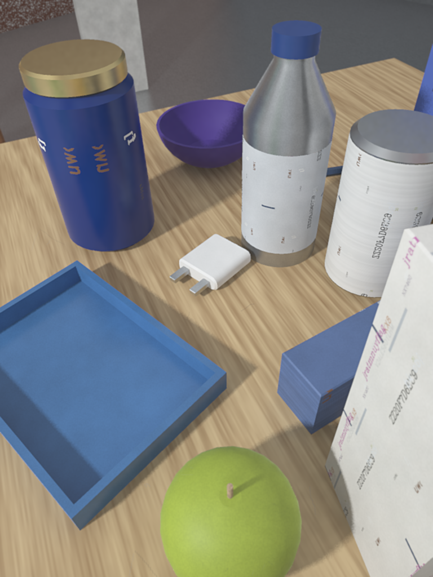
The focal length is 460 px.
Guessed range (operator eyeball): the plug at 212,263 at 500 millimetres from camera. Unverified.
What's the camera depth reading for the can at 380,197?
288 millimetres.
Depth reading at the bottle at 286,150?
305 millimetres.
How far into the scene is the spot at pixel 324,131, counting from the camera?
303 millimetres.
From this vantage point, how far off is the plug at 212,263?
365 millimetres.
